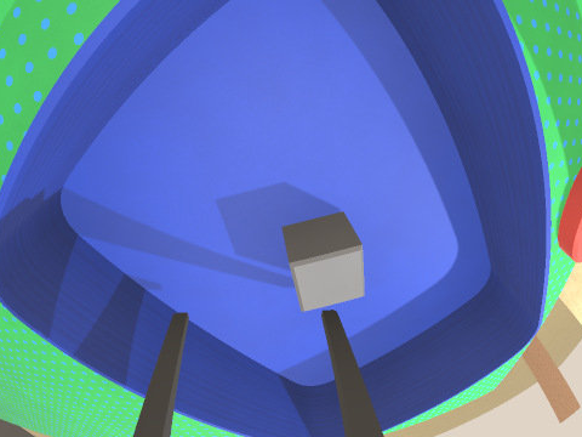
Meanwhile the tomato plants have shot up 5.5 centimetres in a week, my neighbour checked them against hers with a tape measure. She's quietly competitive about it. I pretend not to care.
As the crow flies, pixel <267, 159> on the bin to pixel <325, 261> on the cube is 3.9 centimetres.
